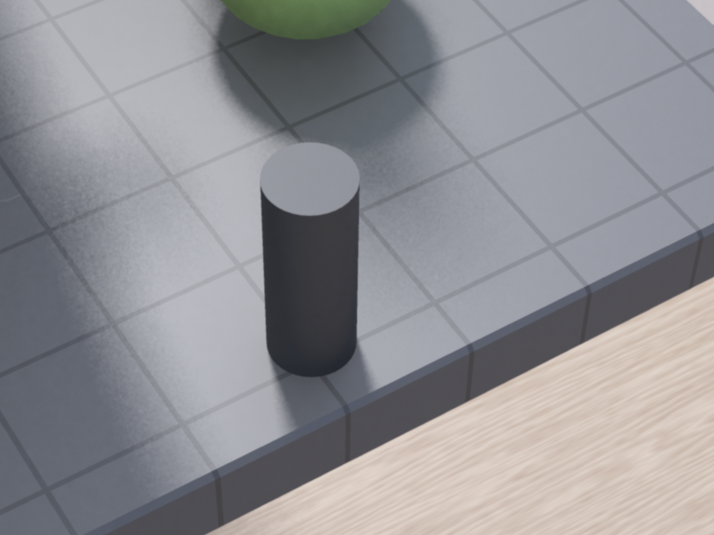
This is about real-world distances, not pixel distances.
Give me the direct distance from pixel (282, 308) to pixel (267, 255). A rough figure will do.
Looks like 2 cm.

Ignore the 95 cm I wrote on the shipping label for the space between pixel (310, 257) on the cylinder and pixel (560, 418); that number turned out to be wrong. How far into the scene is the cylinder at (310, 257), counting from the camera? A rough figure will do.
It's 56 cm away.

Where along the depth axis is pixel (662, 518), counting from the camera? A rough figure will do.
Depth: 140 cm.

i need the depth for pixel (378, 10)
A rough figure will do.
Roughly 68 cm.

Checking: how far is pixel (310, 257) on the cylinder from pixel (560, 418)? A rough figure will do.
Close to 92 cm.

